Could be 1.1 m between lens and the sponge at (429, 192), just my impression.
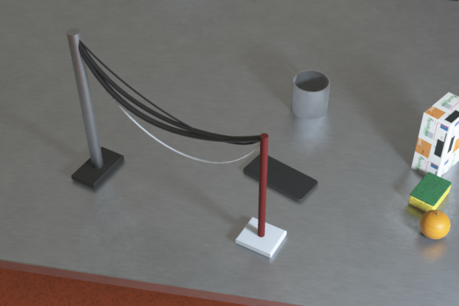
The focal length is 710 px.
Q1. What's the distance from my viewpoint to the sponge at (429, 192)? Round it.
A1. About 1.5 m from the camera.

